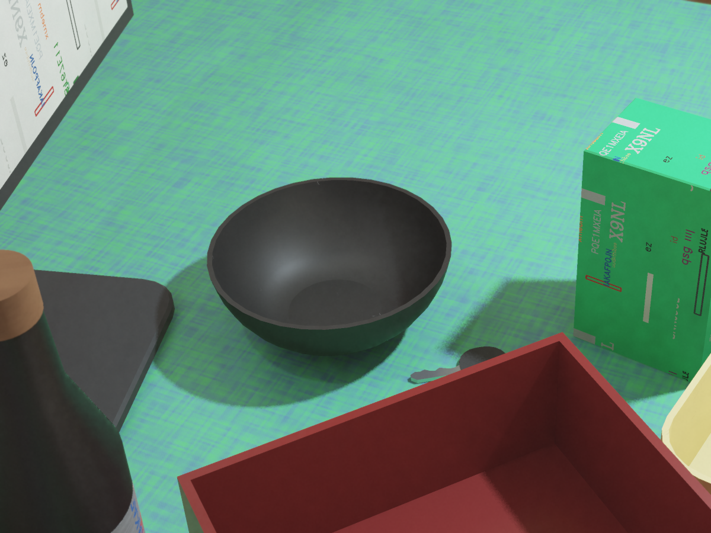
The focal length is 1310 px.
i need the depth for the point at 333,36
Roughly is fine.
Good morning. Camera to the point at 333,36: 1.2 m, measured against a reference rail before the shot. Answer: 1.2 m.
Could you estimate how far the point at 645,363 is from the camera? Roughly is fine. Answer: 0.84 m.
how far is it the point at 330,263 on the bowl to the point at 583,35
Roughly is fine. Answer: 0.39 m.
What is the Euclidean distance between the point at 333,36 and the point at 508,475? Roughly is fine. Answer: 0.55 m.
